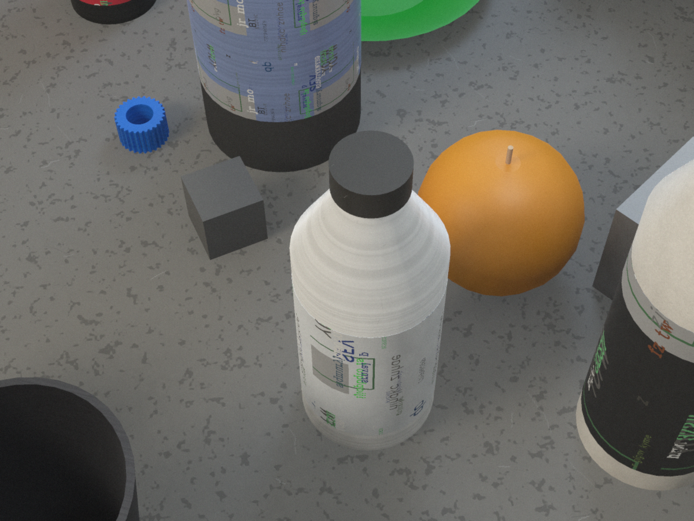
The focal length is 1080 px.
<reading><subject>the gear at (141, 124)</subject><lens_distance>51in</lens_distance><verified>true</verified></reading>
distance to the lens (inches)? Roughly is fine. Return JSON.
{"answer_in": 51}
